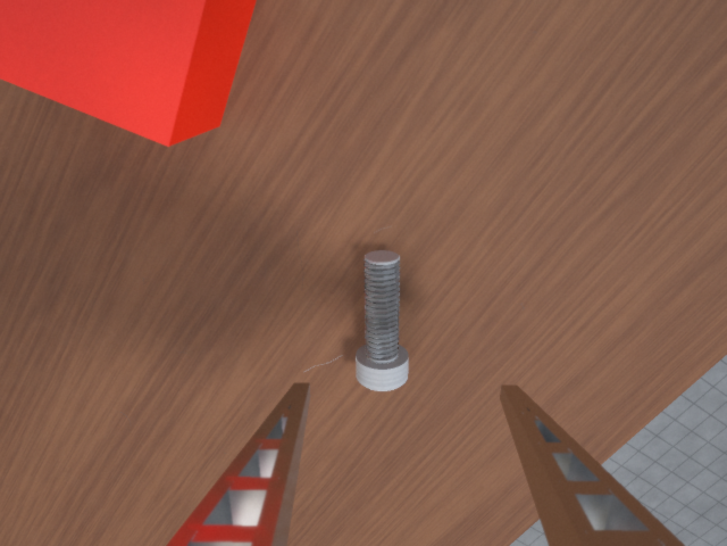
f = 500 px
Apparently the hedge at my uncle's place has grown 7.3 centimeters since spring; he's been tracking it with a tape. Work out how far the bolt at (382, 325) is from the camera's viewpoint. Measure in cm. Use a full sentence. In camera coordinates, the bolt at (382, 325) has a depth of 17 centimeters.
